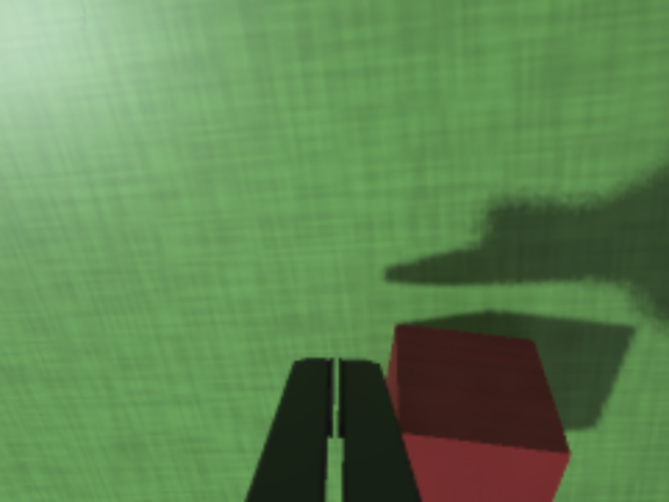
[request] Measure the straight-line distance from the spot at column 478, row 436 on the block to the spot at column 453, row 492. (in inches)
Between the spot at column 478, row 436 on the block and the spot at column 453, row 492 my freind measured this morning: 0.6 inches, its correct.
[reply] No need to estimate: it's 0.6 inches.
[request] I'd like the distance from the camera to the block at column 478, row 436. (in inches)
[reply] The camera is 4.9 inches from the block at column 478, row 436.
